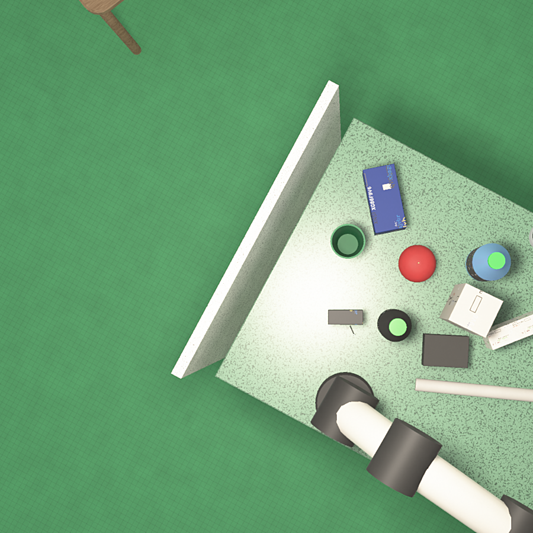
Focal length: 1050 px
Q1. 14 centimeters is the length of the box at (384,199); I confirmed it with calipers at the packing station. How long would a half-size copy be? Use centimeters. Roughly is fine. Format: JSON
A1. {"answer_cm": 7}

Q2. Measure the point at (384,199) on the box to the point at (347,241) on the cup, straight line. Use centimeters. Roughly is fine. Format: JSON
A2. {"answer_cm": 14}

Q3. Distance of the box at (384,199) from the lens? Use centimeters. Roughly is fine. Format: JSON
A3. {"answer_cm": 222}

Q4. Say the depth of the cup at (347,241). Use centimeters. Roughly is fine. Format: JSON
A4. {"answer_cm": 230}

